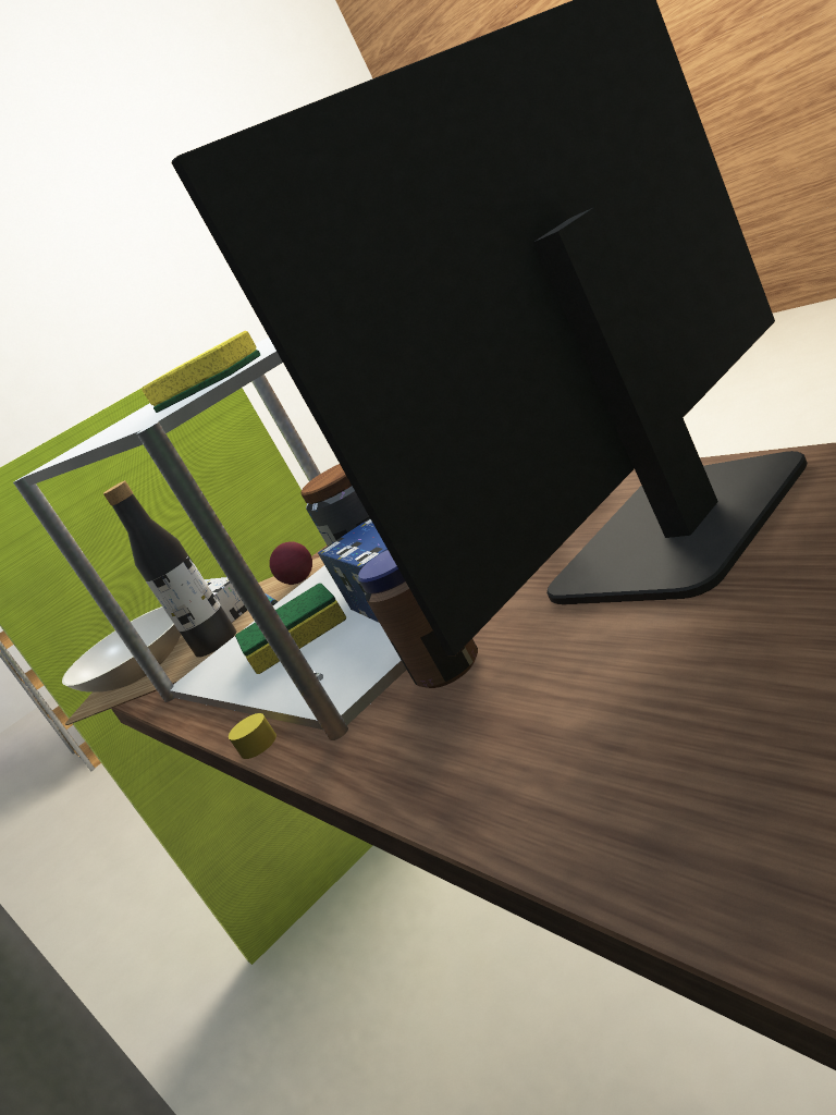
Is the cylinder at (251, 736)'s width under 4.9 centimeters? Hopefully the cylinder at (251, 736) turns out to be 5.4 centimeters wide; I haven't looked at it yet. Yes.
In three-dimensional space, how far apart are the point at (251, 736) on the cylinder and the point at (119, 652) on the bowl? Approx. 53.6 centimeters.
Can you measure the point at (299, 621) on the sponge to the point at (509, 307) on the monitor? Approx. 42.5 centimeters.
